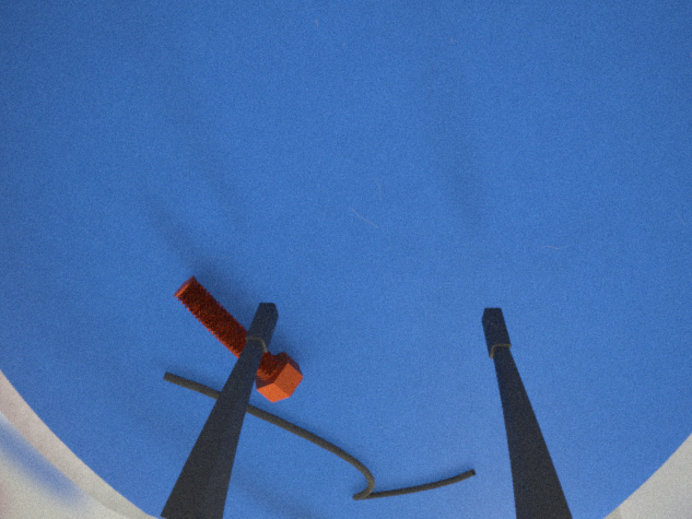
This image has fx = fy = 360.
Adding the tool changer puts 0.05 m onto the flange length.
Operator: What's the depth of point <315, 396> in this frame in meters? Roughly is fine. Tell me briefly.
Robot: Roughly 0.23 m.
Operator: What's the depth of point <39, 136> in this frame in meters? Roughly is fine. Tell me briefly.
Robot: It's about 0.15 m away.
